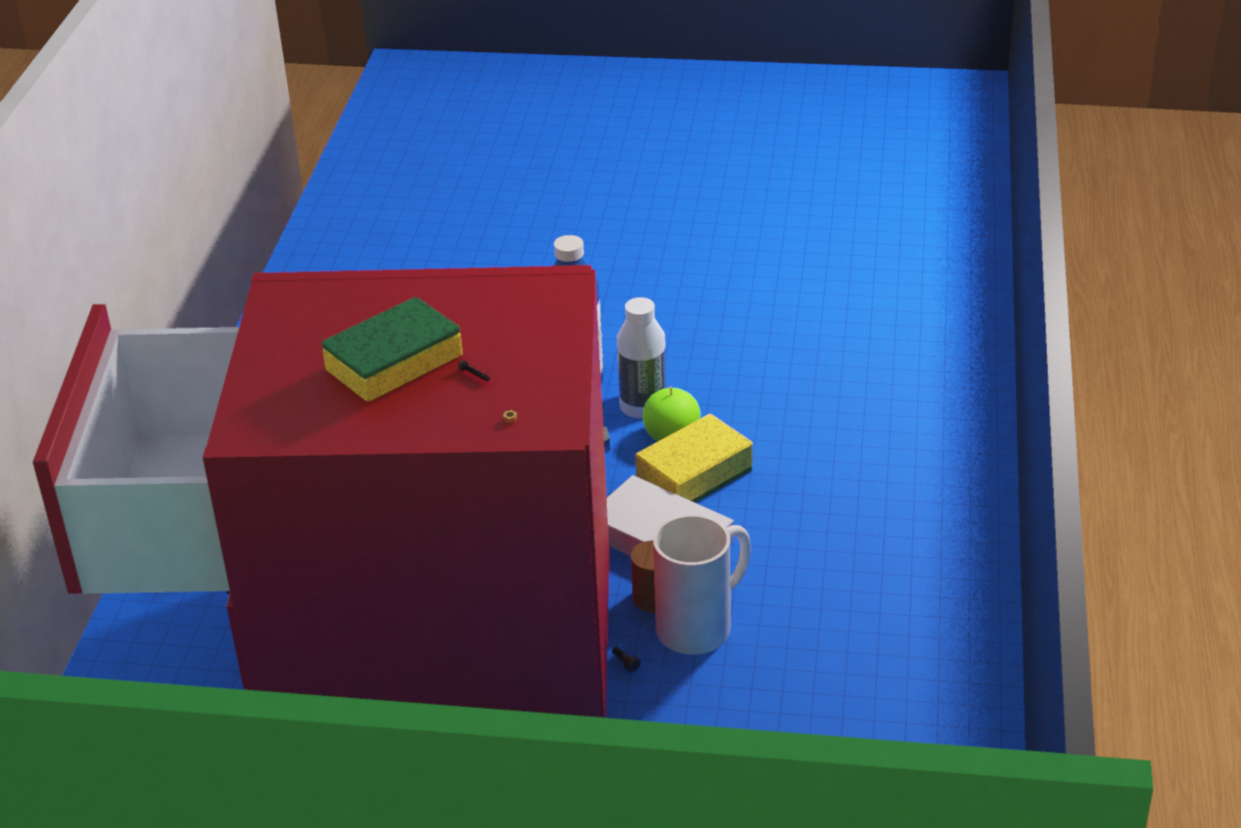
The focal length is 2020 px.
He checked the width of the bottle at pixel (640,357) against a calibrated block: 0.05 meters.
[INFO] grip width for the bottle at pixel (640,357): 0.05 meters
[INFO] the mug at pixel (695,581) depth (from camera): 1.87 meters
